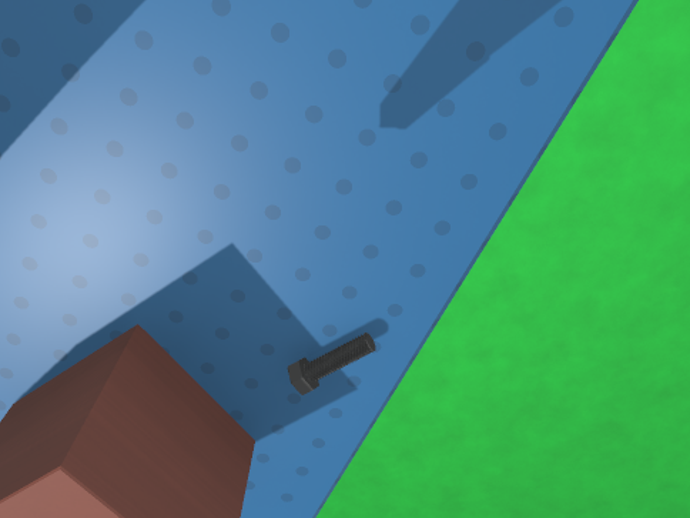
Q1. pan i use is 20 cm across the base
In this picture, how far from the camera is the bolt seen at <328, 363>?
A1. About 17.6 cm

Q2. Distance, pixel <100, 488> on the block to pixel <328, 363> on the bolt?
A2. About 6.7 cm

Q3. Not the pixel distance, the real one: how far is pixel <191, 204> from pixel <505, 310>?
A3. About 104.6 cm

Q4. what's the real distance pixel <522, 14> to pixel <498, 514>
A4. About 144.9 cm

